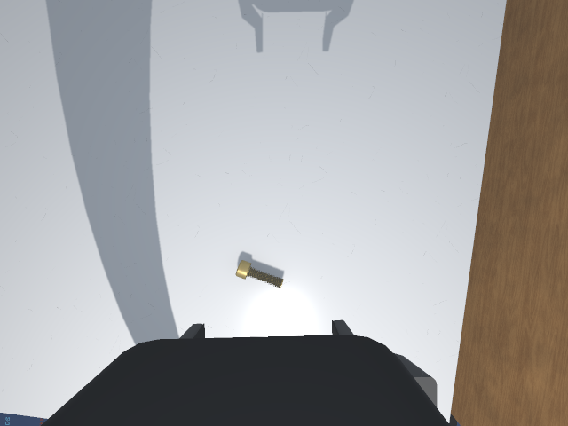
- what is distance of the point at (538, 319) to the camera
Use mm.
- about 441 mm
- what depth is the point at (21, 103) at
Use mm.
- about 461 mm
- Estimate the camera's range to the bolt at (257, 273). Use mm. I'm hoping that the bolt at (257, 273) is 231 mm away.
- about 440 mm
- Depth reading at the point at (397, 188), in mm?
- about 452 mm
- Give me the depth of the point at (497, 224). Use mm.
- about 549 mm
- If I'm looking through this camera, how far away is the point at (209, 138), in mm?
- about 456 mm
